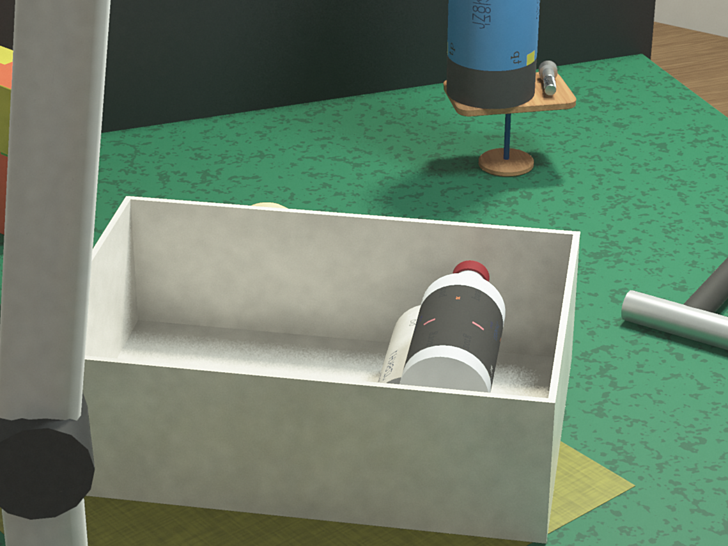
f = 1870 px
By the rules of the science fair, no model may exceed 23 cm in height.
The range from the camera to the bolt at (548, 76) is 186 cm.
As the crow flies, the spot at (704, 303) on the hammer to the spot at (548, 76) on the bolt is 35 cm.
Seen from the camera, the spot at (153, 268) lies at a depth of 159.6 cm.
